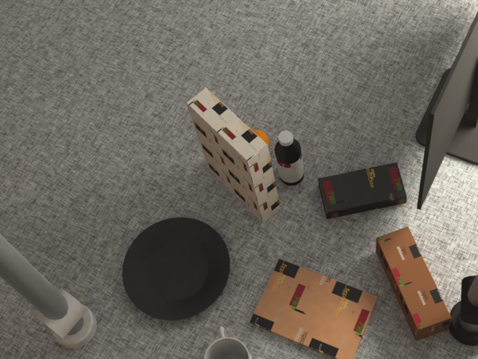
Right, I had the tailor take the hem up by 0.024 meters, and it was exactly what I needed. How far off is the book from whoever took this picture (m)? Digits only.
1.7
